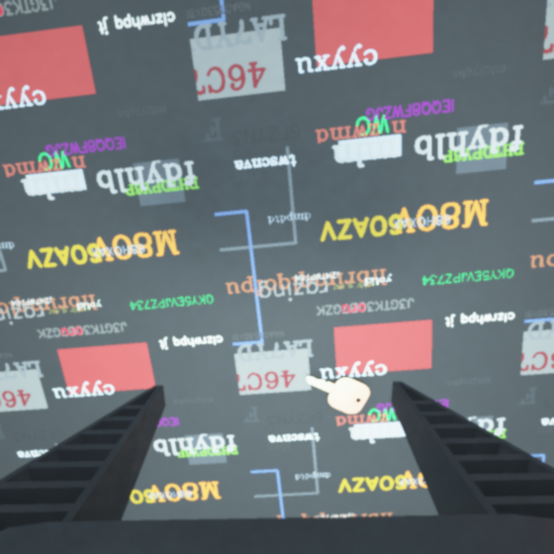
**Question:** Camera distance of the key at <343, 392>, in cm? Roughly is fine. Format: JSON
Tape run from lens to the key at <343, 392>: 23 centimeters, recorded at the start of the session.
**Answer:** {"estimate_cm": 23}

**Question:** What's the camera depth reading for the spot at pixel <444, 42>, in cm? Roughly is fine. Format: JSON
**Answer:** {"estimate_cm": 18}

